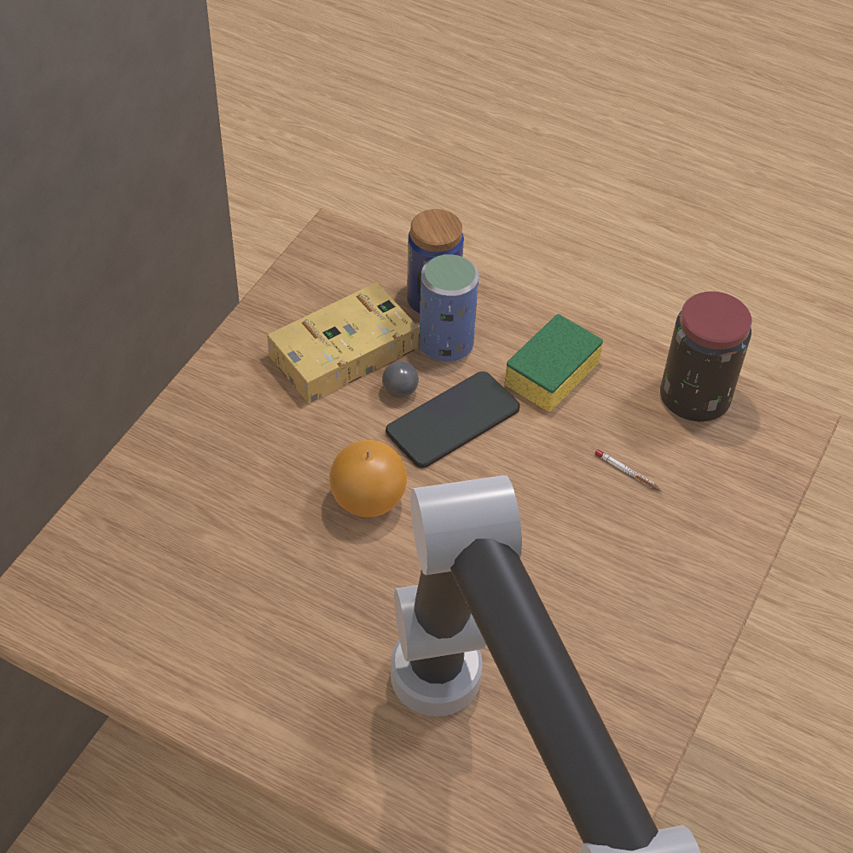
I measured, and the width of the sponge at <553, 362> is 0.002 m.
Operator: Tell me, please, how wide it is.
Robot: It looks closer to 0.08 m, so I'd double-check that 0.002 m.
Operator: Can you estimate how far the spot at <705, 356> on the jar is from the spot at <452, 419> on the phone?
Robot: around 0.29 m
